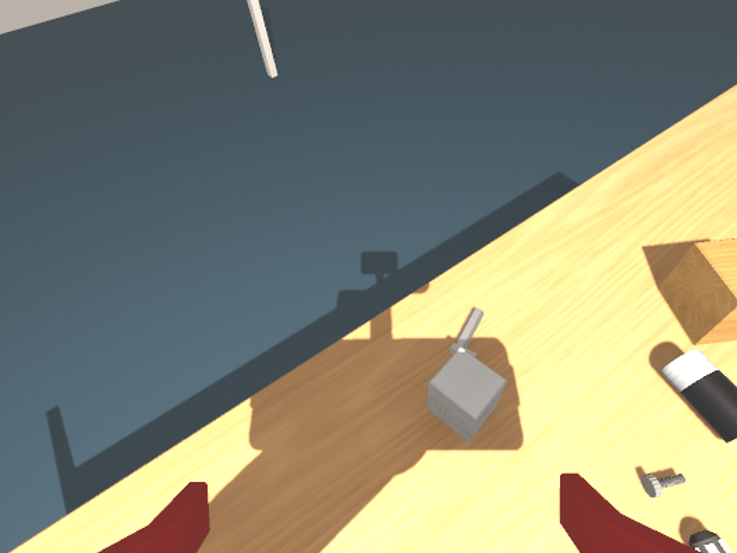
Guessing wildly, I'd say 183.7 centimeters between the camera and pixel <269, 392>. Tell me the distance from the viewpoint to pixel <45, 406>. 125.4 centimeters.
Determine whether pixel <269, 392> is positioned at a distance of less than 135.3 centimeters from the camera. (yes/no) Yes.
